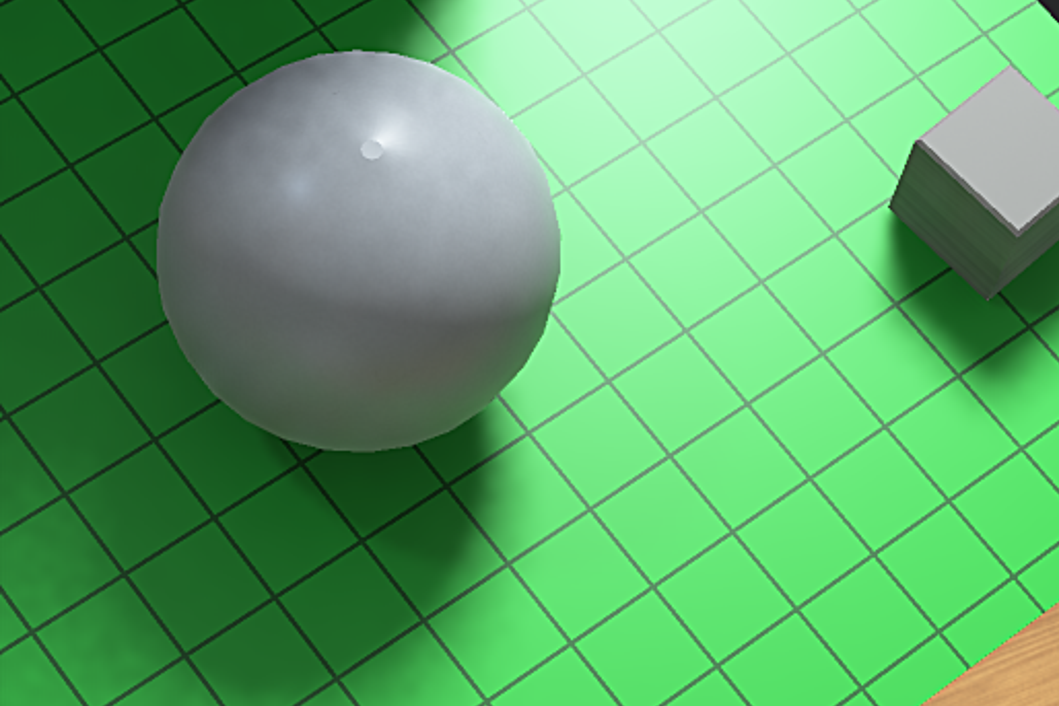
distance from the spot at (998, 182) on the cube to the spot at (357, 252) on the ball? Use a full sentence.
The 3D distance between the spot at (998, 182) on the cube and the spot at (357, 252) on the ball comes to 127 mm.
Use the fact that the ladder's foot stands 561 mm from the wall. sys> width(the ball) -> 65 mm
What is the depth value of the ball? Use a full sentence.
The ball has a depth from the camera of 501 mm.
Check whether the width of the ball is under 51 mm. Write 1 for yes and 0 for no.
0
